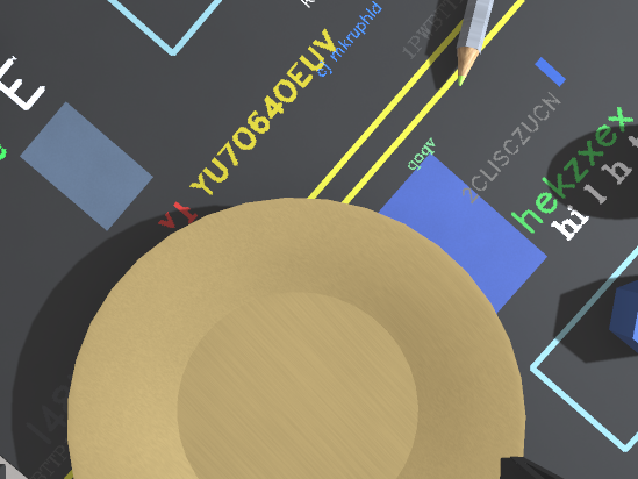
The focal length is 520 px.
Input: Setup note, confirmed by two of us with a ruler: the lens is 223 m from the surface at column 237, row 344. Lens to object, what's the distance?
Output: That 223 m doesn't fit this picture. I'd estimate 223 mm.
